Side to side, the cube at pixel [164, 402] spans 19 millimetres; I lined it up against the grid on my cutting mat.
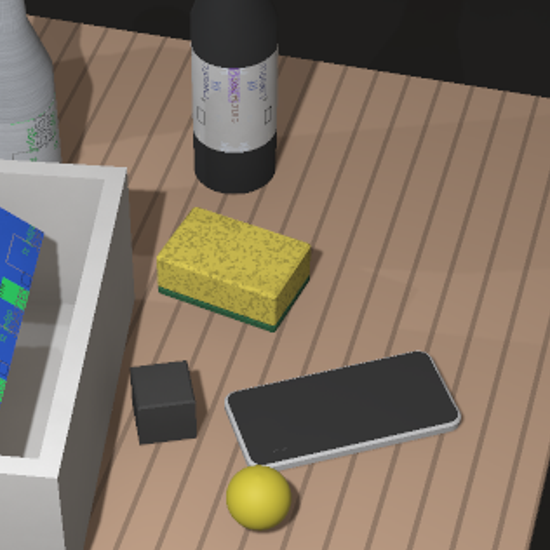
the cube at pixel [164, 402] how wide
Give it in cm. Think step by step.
Real size ≈ 1.9 cm, as given
No estimate is needed, so the answer is 1.9 cm.
